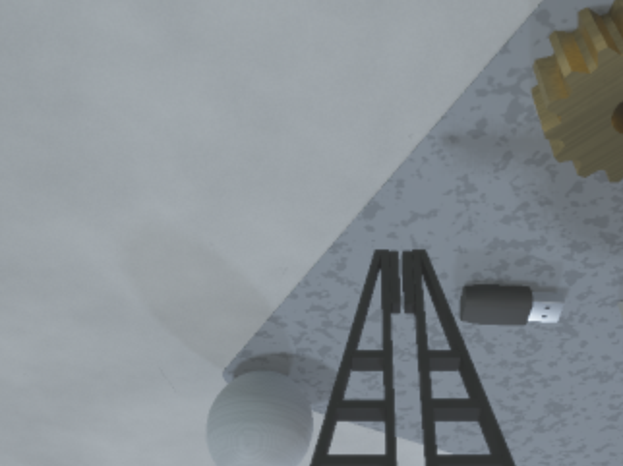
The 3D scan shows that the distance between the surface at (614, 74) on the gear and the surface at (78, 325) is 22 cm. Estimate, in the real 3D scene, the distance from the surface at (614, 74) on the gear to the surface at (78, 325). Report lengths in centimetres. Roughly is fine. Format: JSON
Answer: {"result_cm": 22}
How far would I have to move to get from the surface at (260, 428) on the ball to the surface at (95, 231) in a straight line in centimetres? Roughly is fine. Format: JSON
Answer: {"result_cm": 10}
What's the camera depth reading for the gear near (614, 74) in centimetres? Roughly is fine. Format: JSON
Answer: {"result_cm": 14}
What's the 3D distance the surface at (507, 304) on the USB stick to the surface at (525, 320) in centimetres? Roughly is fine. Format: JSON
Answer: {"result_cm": 1}
